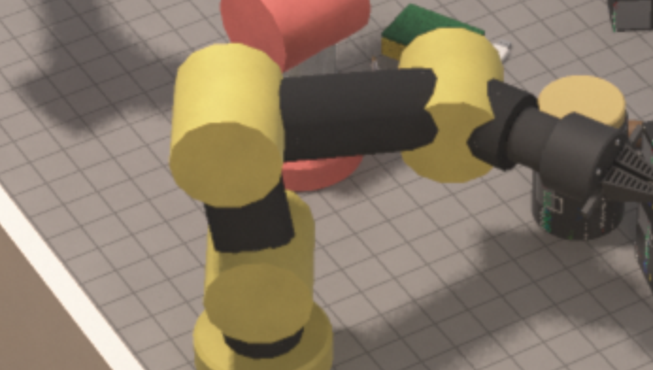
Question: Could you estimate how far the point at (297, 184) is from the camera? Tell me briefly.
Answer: 3.23 m, roughly.

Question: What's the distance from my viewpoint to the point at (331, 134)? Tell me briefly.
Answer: It's about 2.92 m away.

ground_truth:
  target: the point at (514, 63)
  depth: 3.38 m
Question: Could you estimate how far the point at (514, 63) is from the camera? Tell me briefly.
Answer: 3.38 m, going by the figure you gave.

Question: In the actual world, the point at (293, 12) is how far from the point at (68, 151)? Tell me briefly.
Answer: It comes to 0.31 m.

